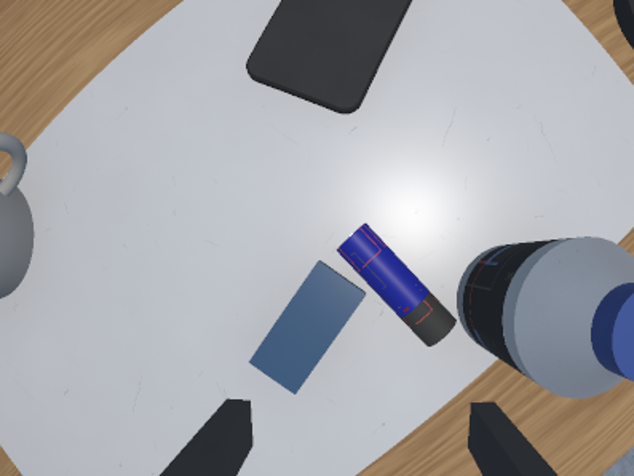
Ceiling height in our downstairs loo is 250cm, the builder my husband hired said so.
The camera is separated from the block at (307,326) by 23cm.
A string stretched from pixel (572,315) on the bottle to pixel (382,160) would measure 14cm.
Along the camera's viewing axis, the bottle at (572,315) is 13cm out.
